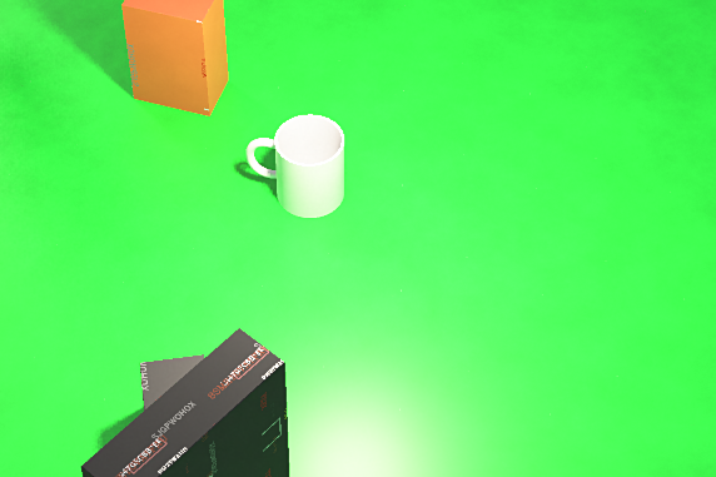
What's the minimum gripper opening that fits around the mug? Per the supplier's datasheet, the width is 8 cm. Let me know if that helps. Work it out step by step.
Physical span = 8.0 cm (your figure)
There's nothing to calculate: the width is 8.0 cm.
